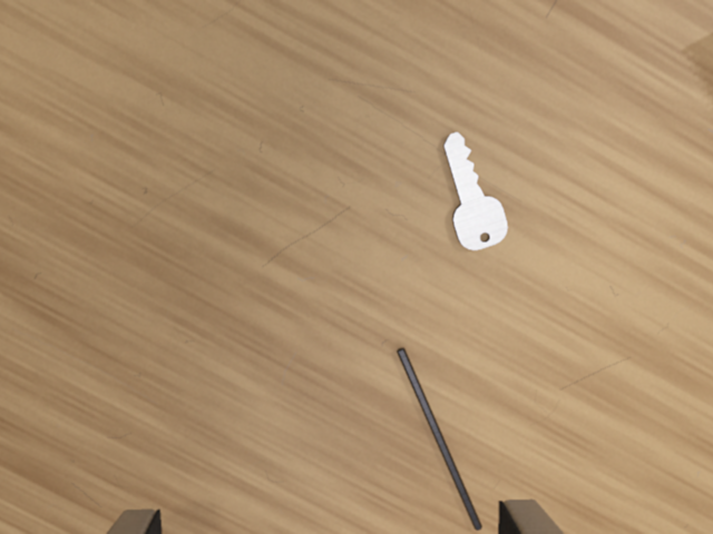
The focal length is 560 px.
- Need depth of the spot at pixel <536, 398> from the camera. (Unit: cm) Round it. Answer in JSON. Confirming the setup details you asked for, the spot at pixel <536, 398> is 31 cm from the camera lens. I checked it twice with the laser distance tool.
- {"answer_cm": 31}
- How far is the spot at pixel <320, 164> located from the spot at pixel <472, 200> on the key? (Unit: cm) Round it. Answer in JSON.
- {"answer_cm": 8}
